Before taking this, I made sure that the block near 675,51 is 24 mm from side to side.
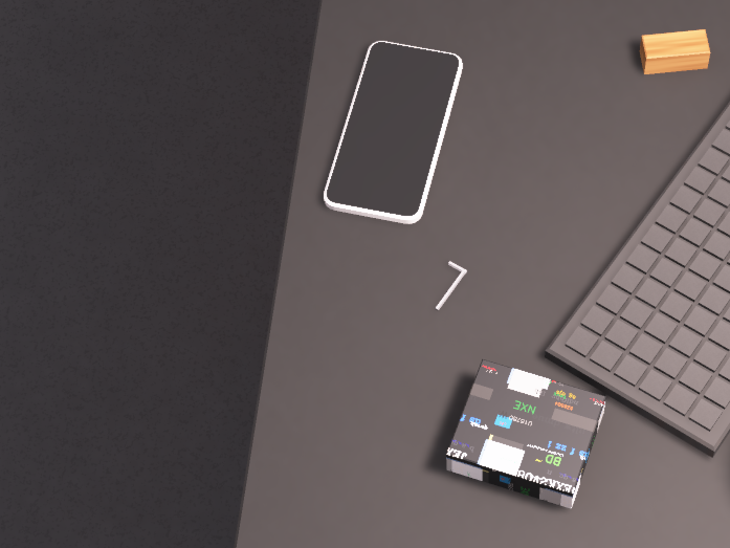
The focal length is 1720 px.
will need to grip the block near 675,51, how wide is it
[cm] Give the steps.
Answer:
Actual size: about 2.4 cm (given)
There's nothing to calculate: the width is 2.4 cm.
